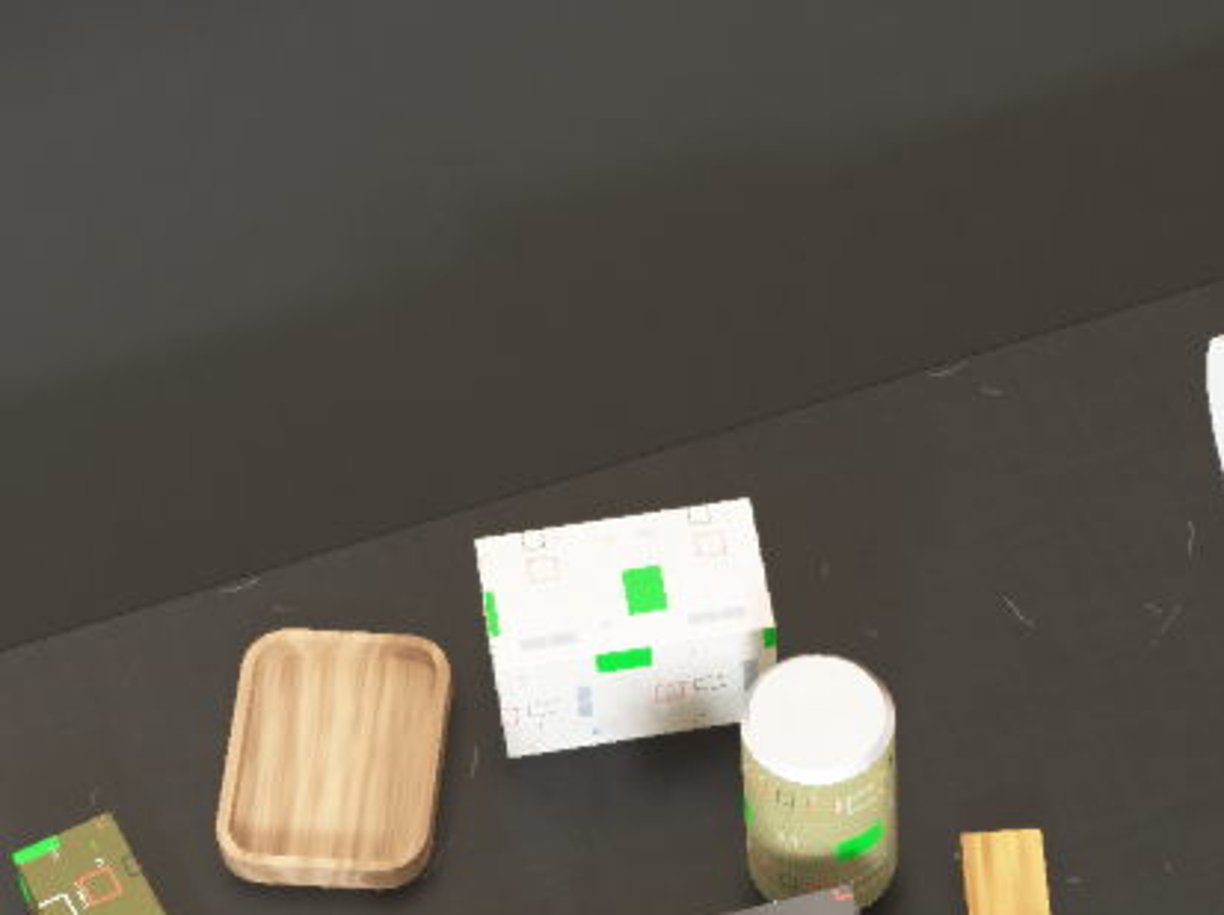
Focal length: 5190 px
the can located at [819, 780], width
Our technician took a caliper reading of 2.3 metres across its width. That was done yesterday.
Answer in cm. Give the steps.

2.3 metres can't be right, so I'll go by the picture.
Depth: about 221.8 cm
Opposite edges: (746, 785), (894, 781)
Span in the image = sqrt((894 - 746)^2 + (785 - 781)^2) = 148 px
True span = depth * span in the image / focal length = 221.8 * 148 / 5190 = 6.3 cm
